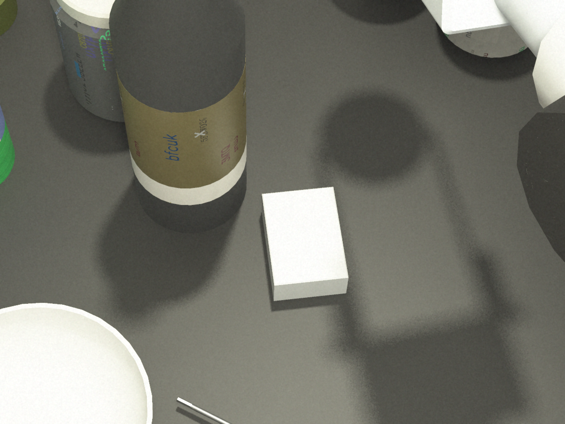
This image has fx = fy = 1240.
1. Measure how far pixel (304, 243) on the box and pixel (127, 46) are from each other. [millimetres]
199
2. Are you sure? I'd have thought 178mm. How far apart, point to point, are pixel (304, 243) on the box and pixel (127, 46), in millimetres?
199
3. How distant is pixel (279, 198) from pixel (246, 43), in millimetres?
149
